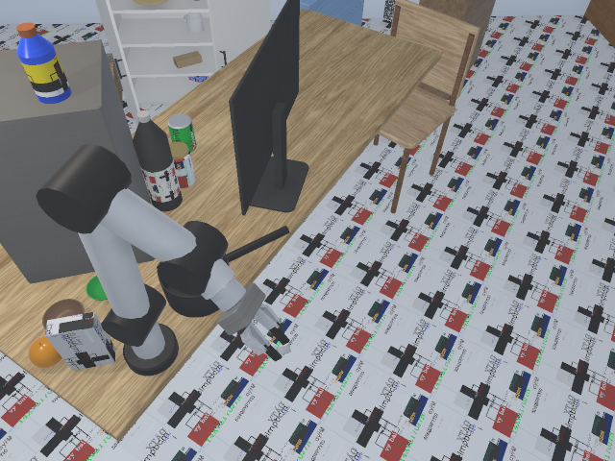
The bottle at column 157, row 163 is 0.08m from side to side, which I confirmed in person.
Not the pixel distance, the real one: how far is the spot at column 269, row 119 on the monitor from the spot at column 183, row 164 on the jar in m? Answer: It comes to 0.29m.
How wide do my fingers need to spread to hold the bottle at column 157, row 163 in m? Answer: 0.08m
